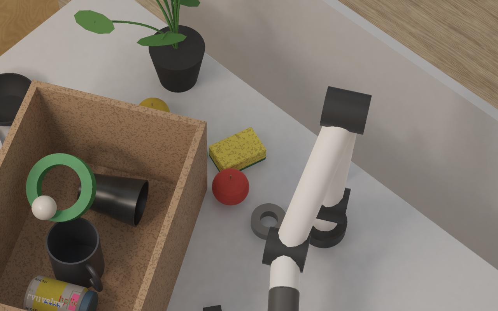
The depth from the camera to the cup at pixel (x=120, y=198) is 1.81 m.
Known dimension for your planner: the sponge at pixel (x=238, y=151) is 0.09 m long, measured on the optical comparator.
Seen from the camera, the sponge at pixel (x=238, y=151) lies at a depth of 1.84 m.
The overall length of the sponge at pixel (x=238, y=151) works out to 0.09 m.
